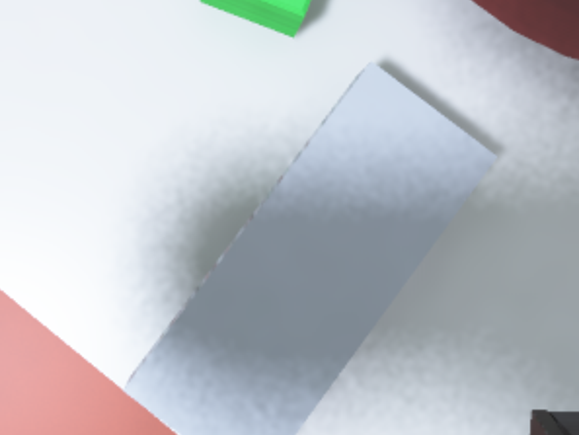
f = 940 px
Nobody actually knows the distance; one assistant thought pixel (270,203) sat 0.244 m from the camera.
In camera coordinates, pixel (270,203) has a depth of 0.23 m.
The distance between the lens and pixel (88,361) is 0.248 m.
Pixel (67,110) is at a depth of 0.249 m.
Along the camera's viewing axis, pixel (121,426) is 0.248 m out.
